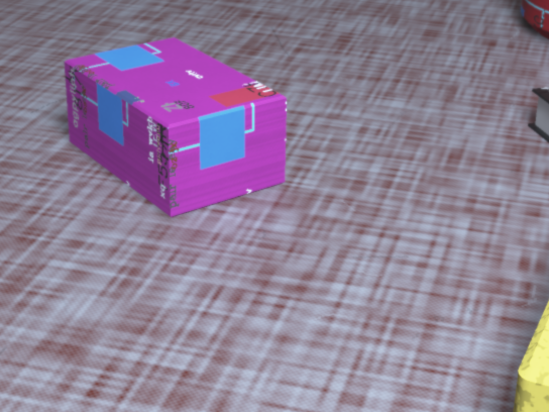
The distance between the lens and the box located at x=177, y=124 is 33.8 cm.
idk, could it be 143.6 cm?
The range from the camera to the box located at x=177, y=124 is 33.8 cm.
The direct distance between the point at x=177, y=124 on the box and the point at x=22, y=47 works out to 16.4 cm.
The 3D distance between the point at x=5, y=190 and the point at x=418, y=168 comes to 13.1 cm.
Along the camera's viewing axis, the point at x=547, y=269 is 32.7 cm out.
